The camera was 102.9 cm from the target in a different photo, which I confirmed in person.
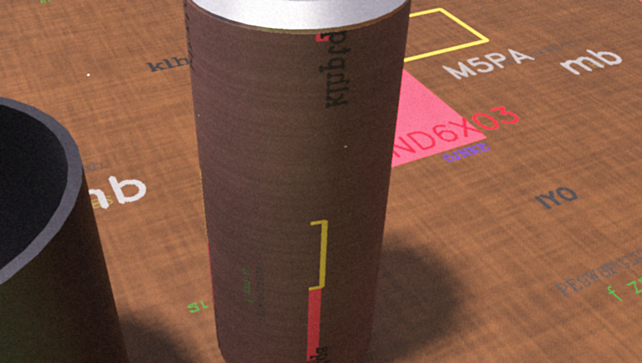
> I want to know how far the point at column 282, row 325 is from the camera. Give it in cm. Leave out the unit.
19.5
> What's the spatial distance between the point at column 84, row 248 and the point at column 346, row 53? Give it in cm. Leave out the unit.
7
